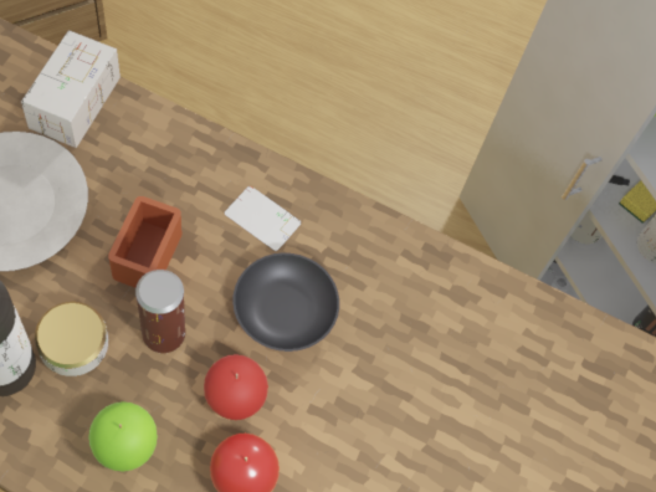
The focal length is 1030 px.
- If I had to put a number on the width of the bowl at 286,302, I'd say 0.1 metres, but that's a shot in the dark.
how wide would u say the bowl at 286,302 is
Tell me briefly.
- I'd put it at 0.13 metres.
